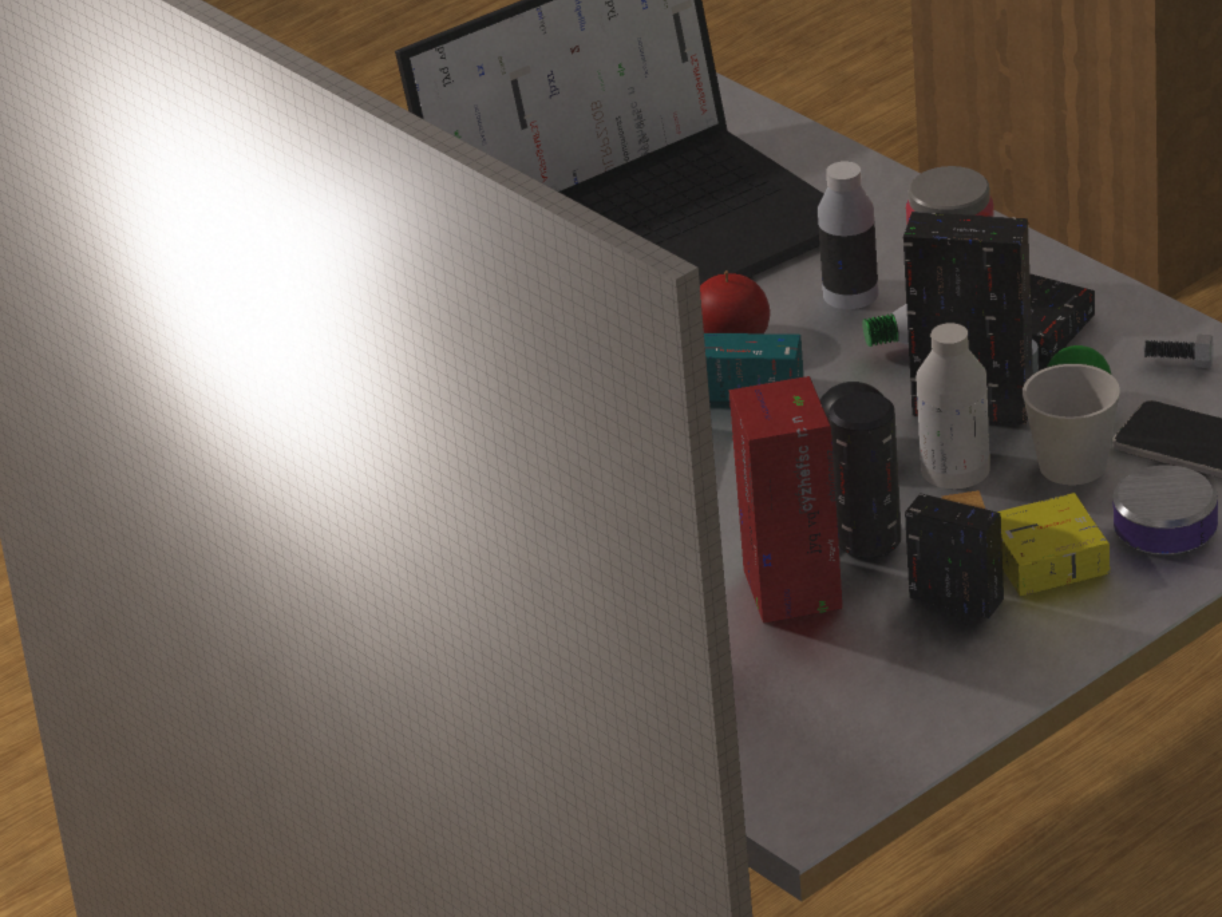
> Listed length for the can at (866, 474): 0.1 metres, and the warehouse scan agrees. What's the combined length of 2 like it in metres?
0.2
